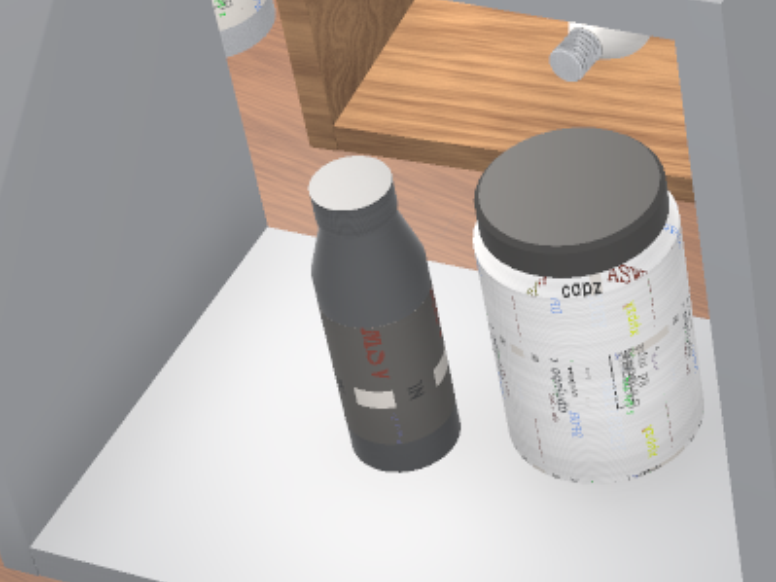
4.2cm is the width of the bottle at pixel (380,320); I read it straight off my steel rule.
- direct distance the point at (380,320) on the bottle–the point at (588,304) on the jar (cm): 8.3
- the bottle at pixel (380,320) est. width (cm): 4.2
